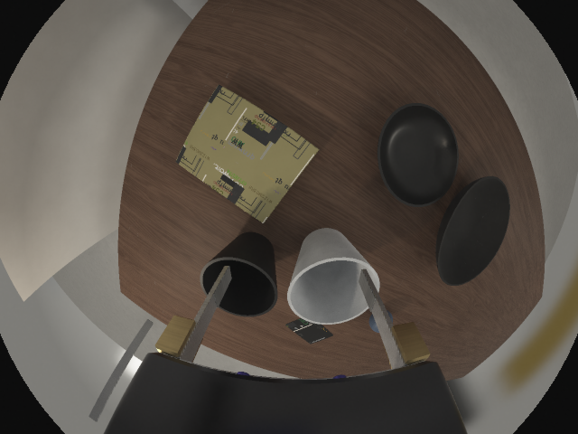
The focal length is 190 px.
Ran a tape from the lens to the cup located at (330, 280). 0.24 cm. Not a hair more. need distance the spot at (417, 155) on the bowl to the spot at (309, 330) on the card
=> approx 0.334 m
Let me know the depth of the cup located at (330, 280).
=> It looks closer to 0.237 m, so I'd double-check that 0.24 cm.
